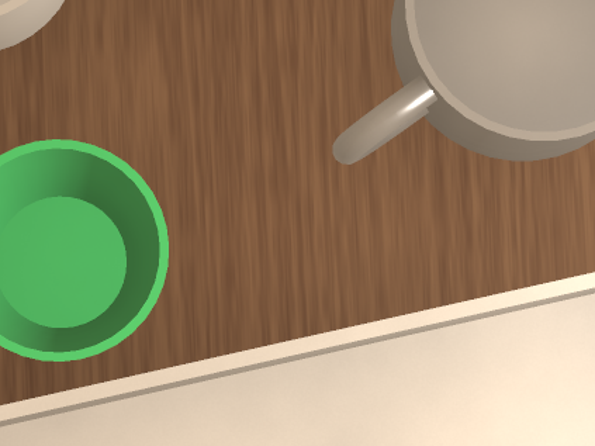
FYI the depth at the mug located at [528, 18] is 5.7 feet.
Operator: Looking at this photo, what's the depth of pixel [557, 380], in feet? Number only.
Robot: 5.7
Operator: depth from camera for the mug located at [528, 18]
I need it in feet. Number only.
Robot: 5.7
